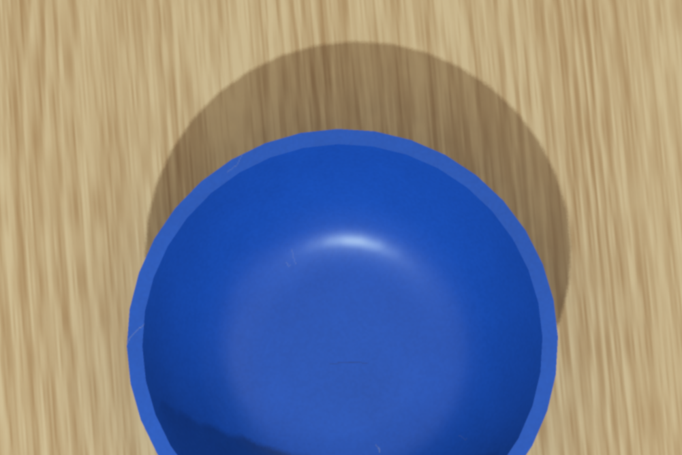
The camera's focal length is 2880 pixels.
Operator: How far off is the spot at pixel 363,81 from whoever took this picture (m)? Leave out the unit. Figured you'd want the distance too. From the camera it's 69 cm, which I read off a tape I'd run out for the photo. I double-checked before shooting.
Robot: 0.69
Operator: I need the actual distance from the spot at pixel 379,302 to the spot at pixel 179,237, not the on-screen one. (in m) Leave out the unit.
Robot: 0.054
